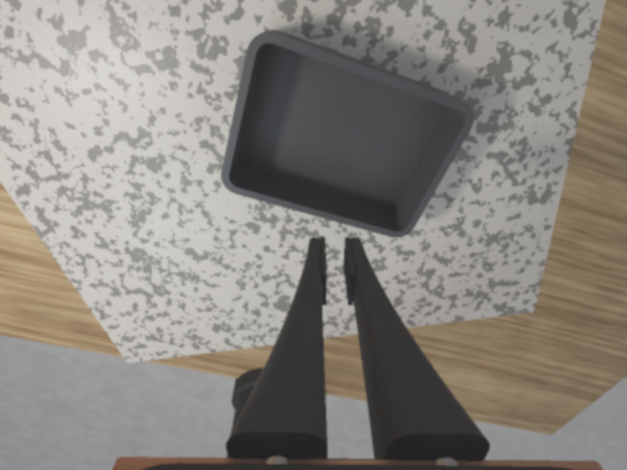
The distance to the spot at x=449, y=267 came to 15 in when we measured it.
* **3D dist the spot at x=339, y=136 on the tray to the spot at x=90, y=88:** 8.3 in.
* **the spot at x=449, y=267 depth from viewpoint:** 15 in.
